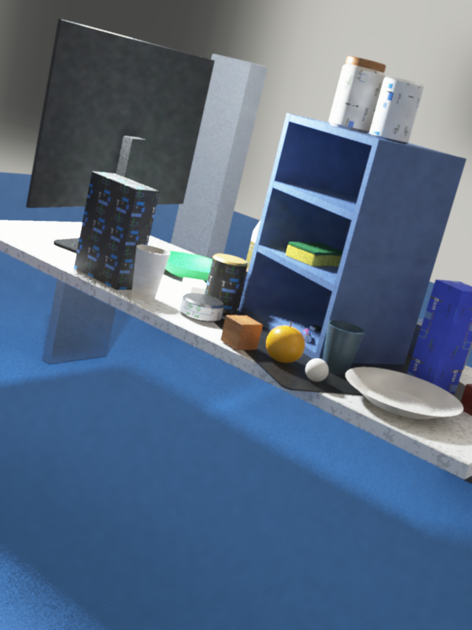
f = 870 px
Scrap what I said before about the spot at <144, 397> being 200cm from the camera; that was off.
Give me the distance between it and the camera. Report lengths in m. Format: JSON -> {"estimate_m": 2.93}
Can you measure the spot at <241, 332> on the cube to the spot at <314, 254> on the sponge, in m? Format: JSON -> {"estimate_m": 0.25}
